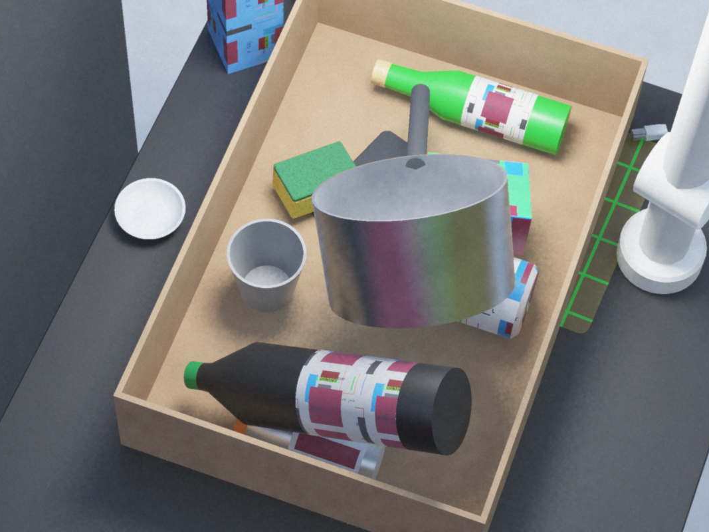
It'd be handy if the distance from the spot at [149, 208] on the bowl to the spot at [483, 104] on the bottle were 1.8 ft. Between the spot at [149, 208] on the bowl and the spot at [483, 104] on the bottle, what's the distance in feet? 1.3 ft
